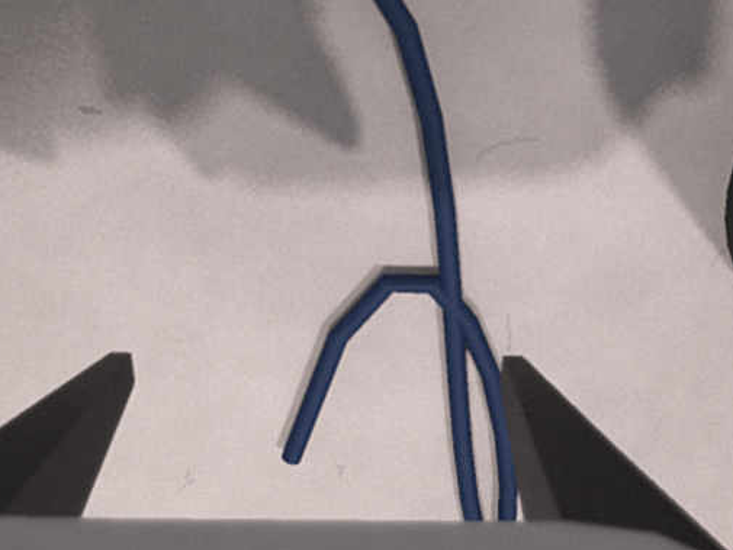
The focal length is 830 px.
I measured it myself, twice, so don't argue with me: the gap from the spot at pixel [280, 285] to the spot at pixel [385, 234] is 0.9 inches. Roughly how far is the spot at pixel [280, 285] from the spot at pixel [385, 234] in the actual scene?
0.9 inches
